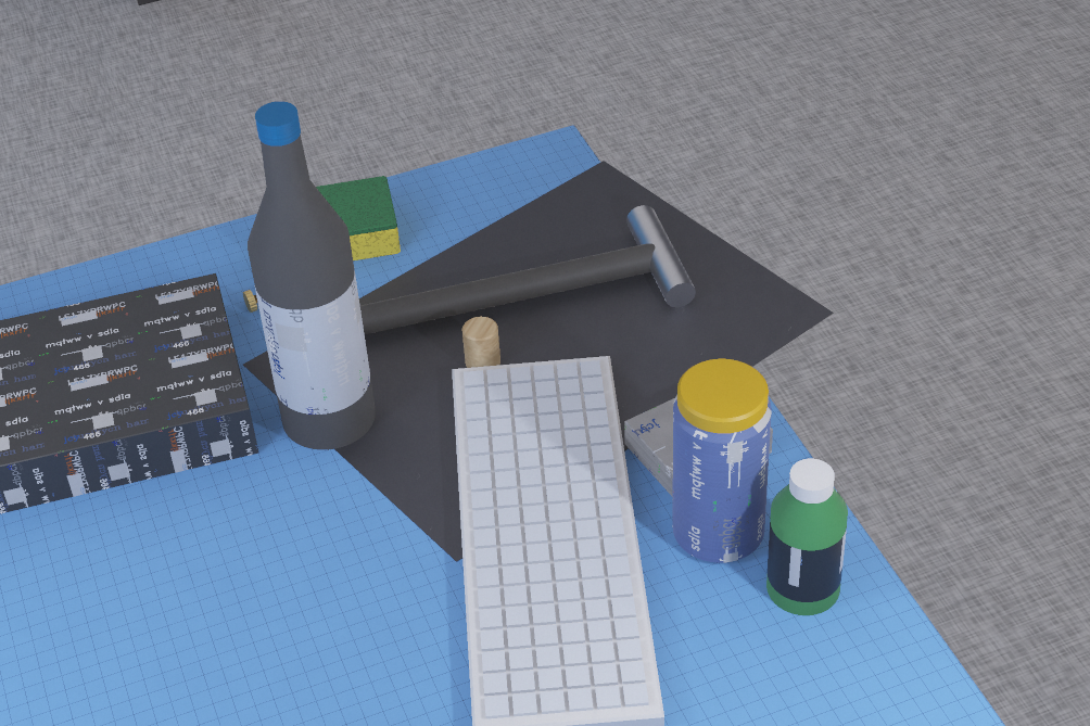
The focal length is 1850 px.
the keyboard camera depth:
4.5 feet
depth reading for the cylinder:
4.9 feet
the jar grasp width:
0.2 feet
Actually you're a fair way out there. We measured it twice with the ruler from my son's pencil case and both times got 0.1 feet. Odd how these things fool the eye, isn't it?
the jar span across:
0.1 feet
